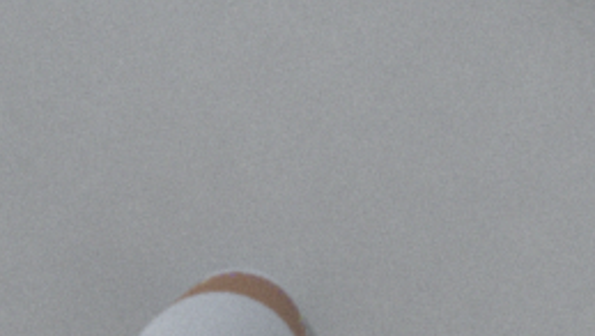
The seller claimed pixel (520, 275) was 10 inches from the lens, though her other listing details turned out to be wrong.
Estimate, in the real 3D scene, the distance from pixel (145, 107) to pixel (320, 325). approximately 3.5 inches
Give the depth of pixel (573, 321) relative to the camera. approximately 11.2 inches
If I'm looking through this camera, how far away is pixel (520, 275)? approximately 11.2 inches
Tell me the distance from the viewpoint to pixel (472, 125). approximately 11.3 inches
